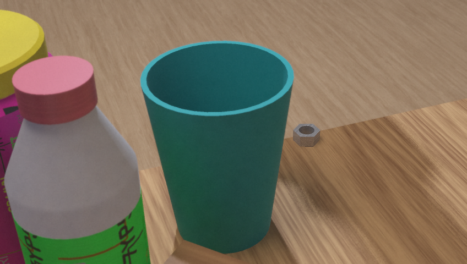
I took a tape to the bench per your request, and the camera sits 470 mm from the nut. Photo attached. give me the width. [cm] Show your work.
Distance ≈ 47.0 cm (as stated)
Opposite edges: (293, 135), (319, 135)
Size in pixels = 319 - 293 = 26 px
Focal length ≈ 690 px
Physical size = distance * size in pixels / focal length = 47.0 * 26 / 690 = 1.8 cm
